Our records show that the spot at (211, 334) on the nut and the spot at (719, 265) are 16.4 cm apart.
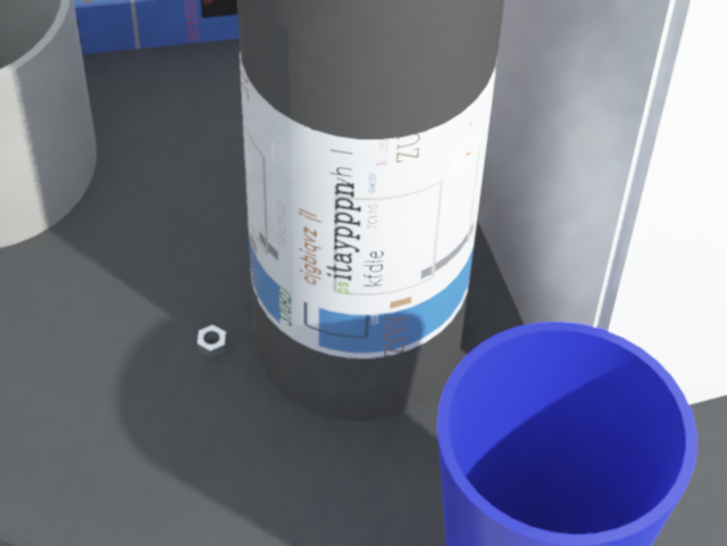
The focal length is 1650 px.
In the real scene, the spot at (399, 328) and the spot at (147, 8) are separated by 18.1 cm, point to point.
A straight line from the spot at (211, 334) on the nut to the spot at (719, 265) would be 16.4 cm long.
